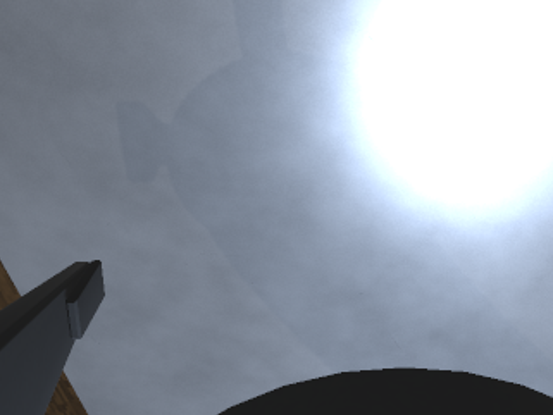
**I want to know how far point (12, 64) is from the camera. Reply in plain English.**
That's 28.4 centimeters.

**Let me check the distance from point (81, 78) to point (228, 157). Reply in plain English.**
Roughly 7 centimeters.

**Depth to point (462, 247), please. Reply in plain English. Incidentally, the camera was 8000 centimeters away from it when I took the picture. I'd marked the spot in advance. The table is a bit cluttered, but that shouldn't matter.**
I think there's been a mix-up: it looks like 31.3 centimeters, not 8000 centimeters.

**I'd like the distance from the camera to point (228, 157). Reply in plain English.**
It's about 29.9 centimeters away.

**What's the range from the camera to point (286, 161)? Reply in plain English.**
Maybe 29.5 centimeters.

